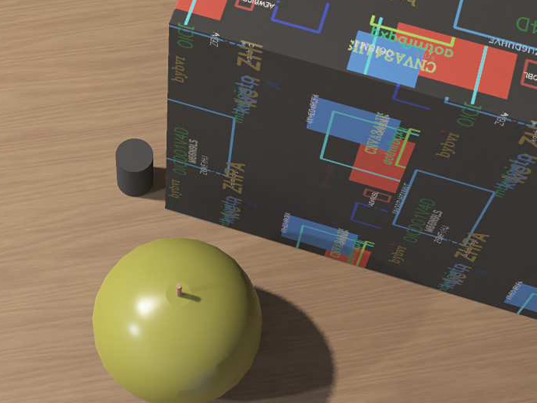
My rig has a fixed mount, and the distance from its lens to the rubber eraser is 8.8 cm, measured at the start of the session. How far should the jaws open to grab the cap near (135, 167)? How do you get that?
Distance from the camera ≈ 60.8 cm
Opposite edges: (116, 167), (152, 167)
Apparent size = 152 - 116 = 36 px
Focal length ≈ 1230 px
True size = distance from the camera * apparent size / focal length = 60.8 * 36 / 1230 = 1.8 cm
